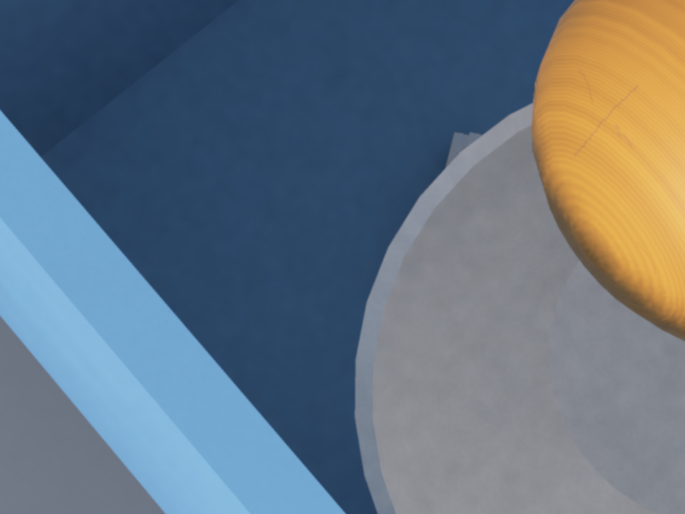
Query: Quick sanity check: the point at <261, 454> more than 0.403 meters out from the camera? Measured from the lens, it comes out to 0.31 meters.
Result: nope
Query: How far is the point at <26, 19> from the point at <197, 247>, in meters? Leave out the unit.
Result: 0.081
